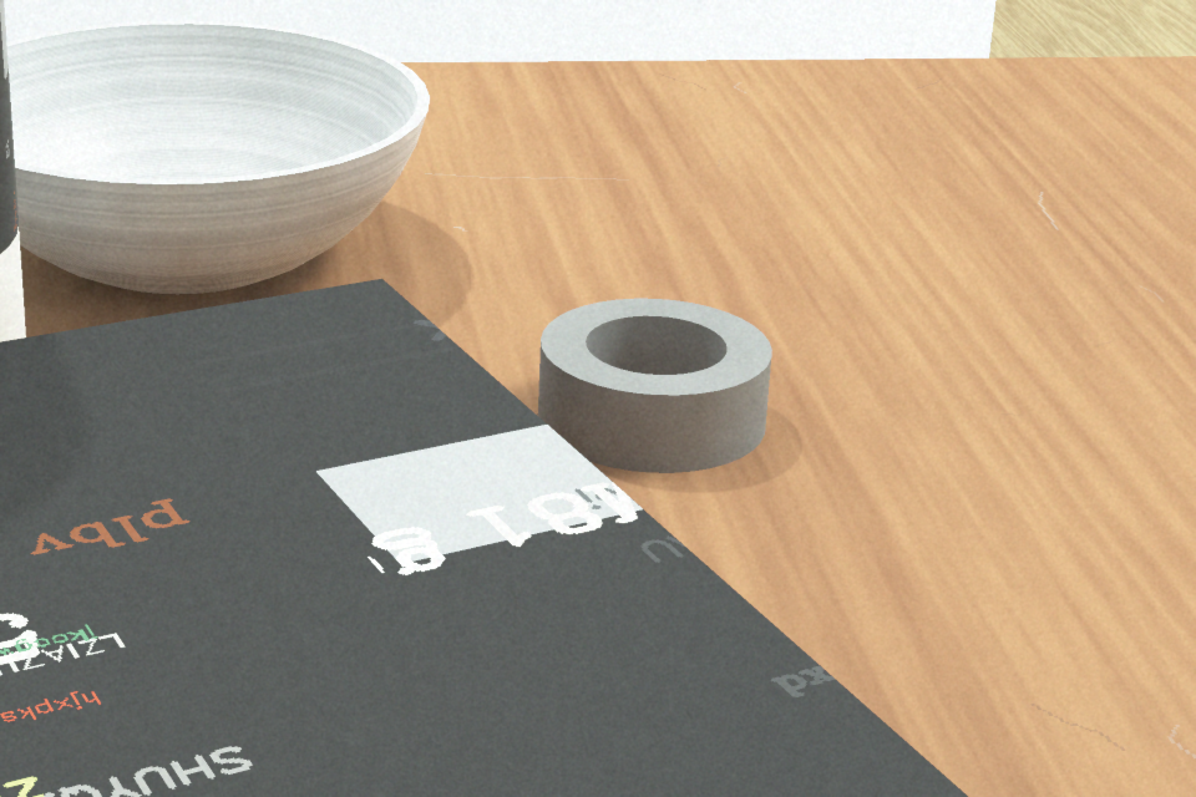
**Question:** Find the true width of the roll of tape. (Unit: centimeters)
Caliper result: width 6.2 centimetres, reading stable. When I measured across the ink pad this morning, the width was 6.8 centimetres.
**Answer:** 6.2 centimetres

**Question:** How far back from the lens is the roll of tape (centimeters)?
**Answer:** 62.4 centimetres

